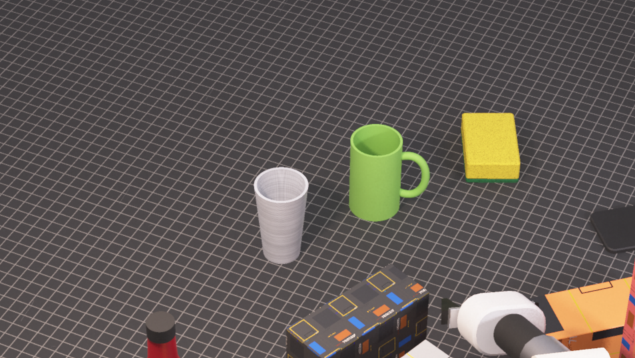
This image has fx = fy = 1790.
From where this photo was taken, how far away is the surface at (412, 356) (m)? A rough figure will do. roughly 1.7 meters
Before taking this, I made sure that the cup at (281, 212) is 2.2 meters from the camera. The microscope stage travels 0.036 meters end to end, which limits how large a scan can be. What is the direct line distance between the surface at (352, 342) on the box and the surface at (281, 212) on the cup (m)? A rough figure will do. roughly 0.4 meters
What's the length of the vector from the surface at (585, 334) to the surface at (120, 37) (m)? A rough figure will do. roughly 0.9 meters
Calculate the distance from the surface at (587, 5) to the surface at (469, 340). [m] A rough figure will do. roughly 0.9 meters
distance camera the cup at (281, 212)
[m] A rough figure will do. 2.2 meters
